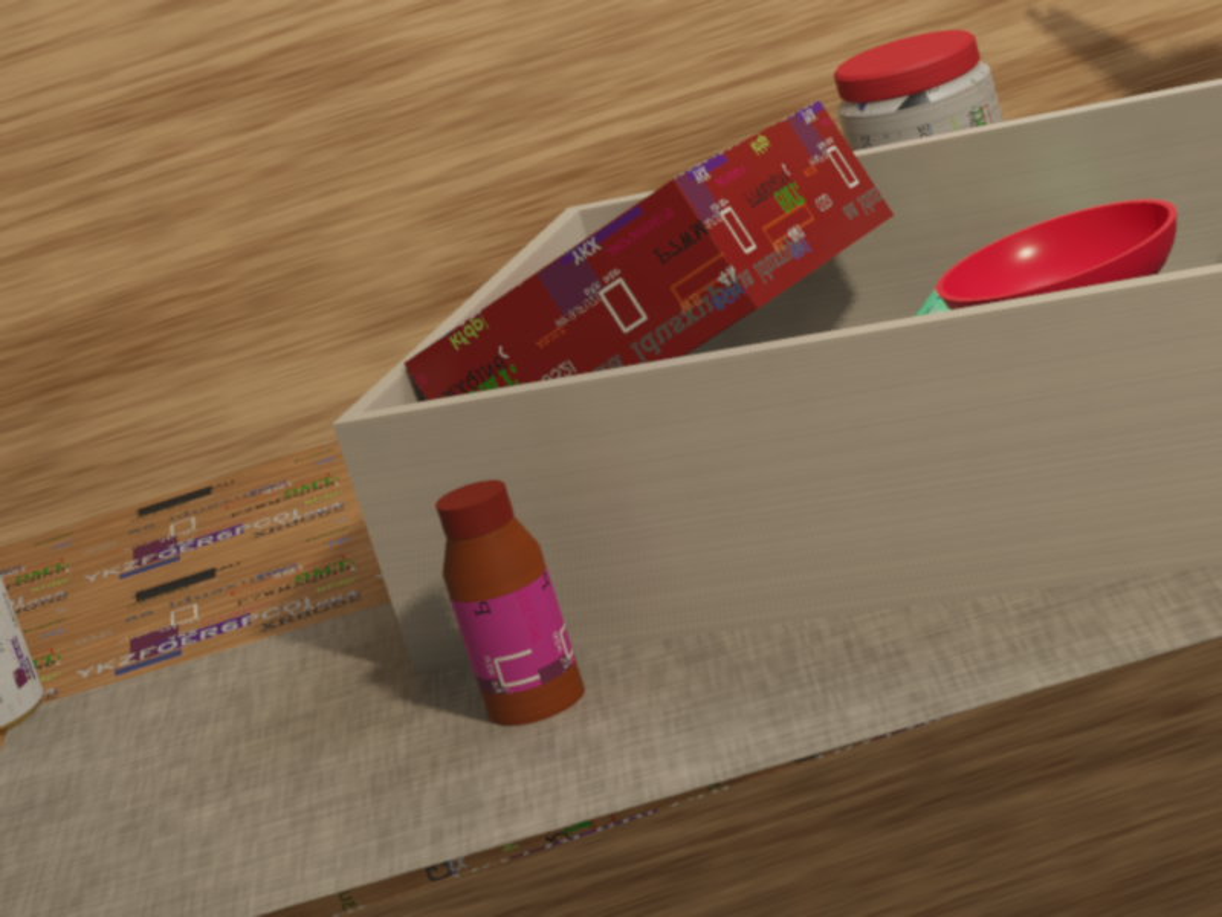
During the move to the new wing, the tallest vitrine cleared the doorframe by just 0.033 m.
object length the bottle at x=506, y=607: 0.1 m
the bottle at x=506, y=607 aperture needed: 0.04 m
